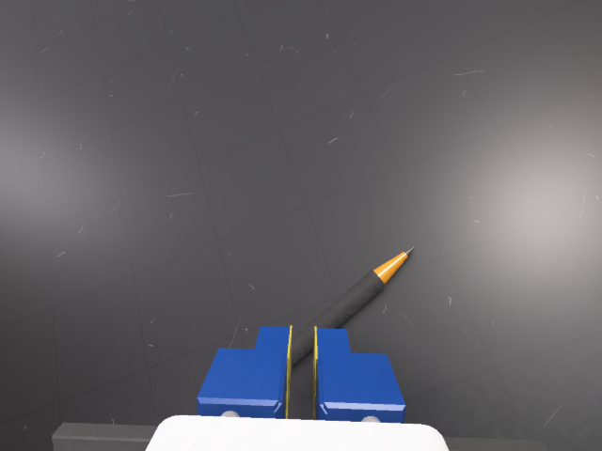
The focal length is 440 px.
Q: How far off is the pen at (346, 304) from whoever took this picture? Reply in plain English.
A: That's 19.6 centimeters.
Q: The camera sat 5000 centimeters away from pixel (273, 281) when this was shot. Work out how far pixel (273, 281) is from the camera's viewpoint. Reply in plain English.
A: About 21.8 centimeters, going by the photo. Is 5000 centimeters a typo?
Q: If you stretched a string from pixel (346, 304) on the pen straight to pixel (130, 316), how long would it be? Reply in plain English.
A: ~11.6 centimeters
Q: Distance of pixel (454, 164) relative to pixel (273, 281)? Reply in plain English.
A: About 10.6 centimeters, straight-line.
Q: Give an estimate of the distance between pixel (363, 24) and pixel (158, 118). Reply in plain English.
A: Somewhere around 13.6 centimeters.
